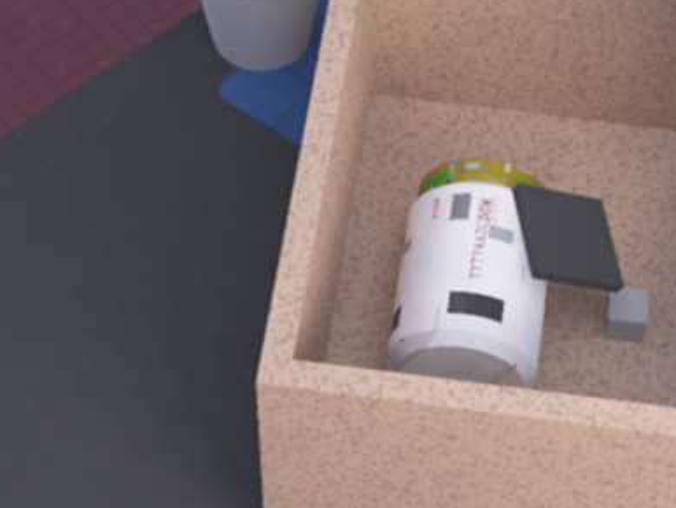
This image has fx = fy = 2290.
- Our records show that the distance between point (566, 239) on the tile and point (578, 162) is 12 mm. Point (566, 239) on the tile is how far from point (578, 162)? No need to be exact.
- About 12 centimetres, going by the photo. Is 12 mm a typo?
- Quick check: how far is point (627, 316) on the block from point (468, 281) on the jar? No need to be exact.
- 11 centimetres
